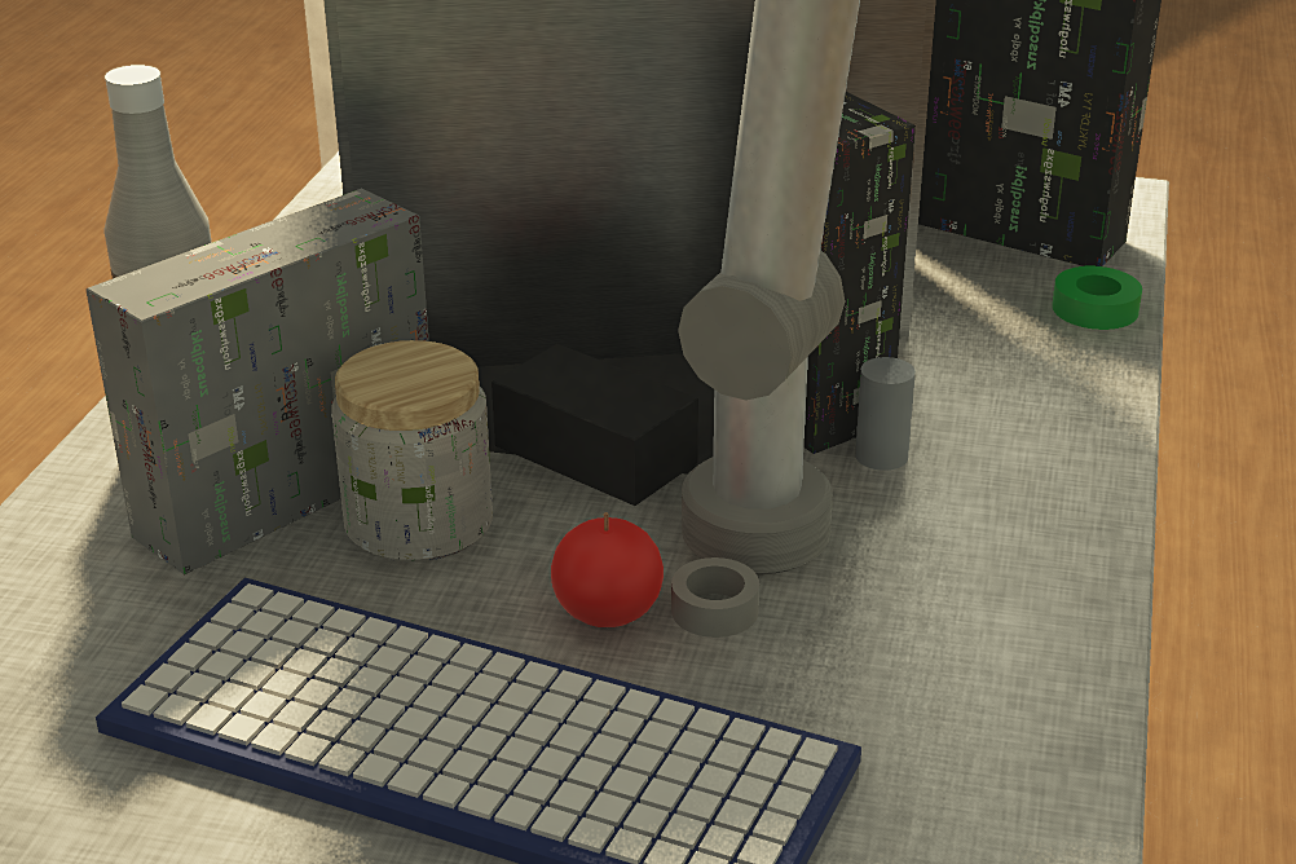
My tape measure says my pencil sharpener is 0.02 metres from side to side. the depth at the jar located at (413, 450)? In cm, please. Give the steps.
True span: about 8.4 cm
Opposite edges: (336, 458), (488, 443)
Apparent span = sqrt((488 - 336)^2 + (458 - 443)^2) = 153 px
Focal length: about 1920 px
Depth = focal length * true span / apparent span = 1920 * 8.4 / 153 = 105.4 cm
